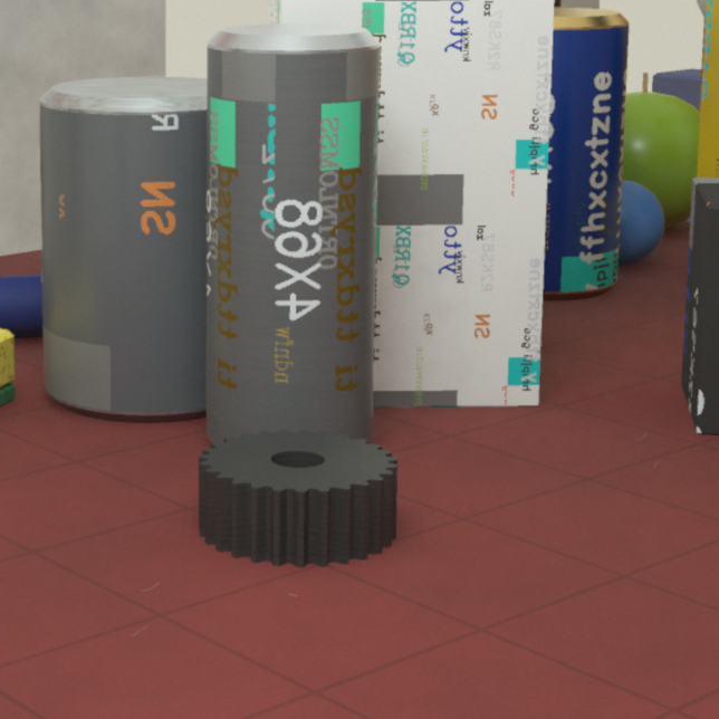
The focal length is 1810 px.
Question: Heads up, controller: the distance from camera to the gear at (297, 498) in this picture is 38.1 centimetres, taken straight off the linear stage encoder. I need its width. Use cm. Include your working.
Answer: Distance ≈ 38.1 cm (given)
Endpoints: (199, 498), (396, 498)
Span in pixels = 396 - 199 = 197 px
Physical span = distance · span in pixels / focal length = 38.1 · 197 / 1810 = 4.1 cm
